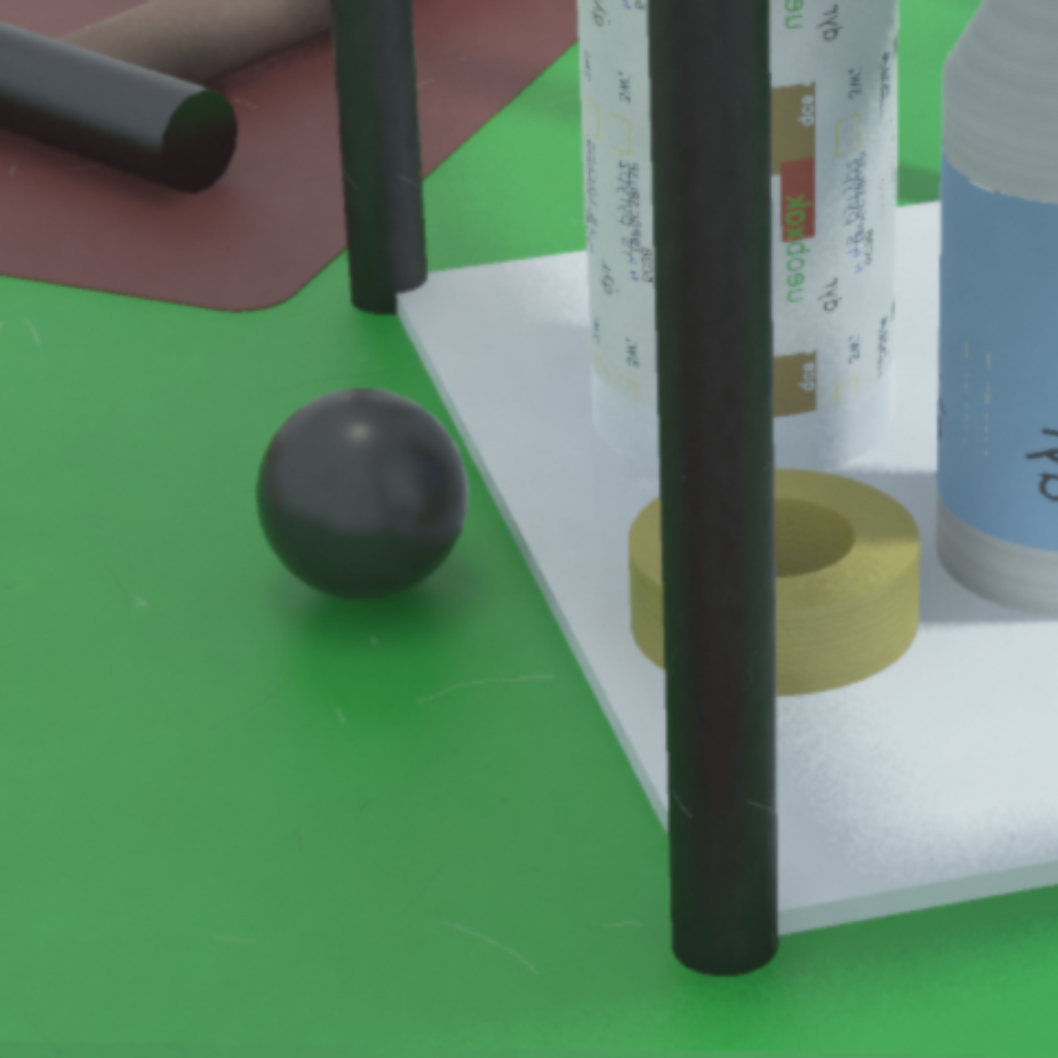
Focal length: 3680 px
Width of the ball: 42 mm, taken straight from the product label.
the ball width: 42 mm.
